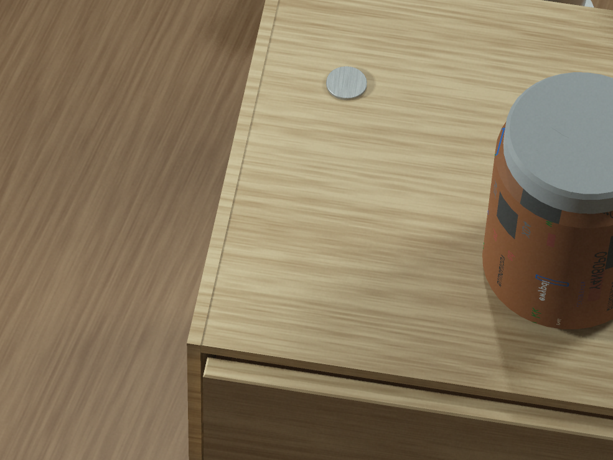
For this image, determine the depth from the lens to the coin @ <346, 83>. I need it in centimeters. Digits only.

155

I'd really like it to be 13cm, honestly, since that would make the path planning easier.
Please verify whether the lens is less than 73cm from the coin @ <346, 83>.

No

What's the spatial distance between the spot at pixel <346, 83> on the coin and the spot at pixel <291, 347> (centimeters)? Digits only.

17

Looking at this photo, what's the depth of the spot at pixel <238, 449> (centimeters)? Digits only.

151

